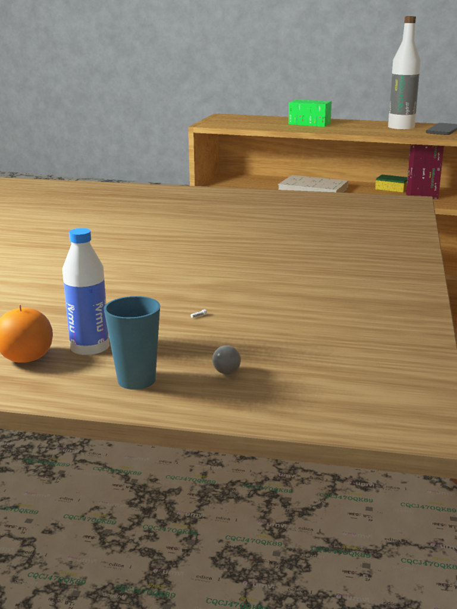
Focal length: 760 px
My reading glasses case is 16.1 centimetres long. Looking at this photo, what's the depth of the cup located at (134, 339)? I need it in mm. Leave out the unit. 987
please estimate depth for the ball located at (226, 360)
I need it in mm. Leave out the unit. 1039
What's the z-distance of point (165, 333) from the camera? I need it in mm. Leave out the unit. 1186
